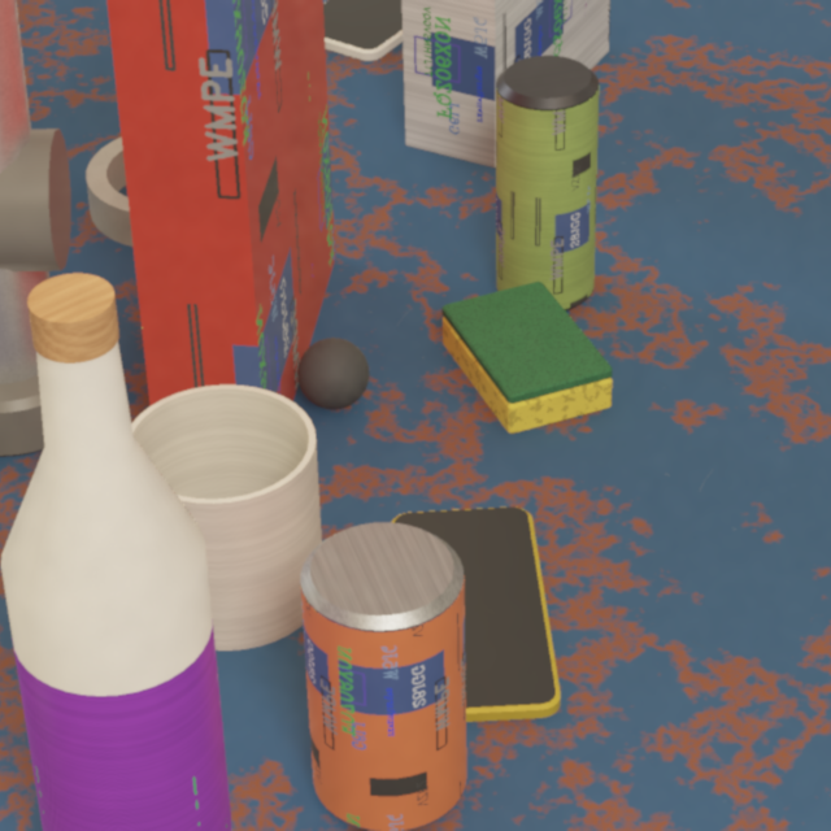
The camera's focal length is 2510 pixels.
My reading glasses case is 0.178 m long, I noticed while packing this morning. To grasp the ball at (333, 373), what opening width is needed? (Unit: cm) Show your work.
Depth ~ 128.6 cm
Opposite edges: (297, 373), (368, 373)
Span in pixels = 368 - 297 = 71 px
Real span = depth * span in pixels / focal length = 128.6 * 71 / 2510 = 3.6 cm
